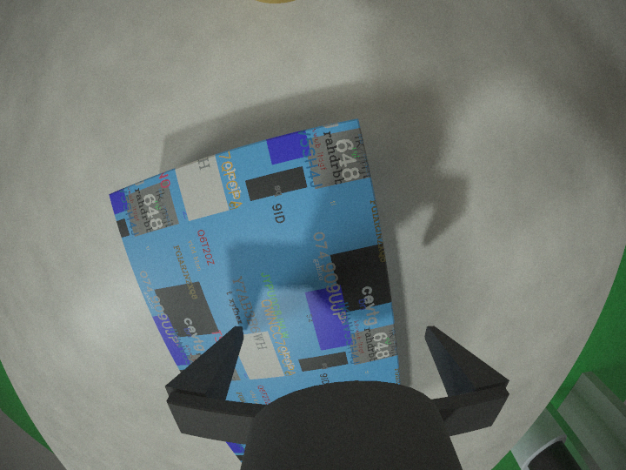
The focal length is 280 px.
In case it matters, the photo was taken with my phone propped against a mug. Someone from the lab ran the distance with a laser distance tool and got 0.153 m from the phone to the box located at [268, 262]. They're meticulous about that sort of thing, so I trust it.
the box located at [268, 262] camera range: 0.153 m.
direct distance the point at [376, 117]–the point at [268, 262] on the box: 0.129 m.
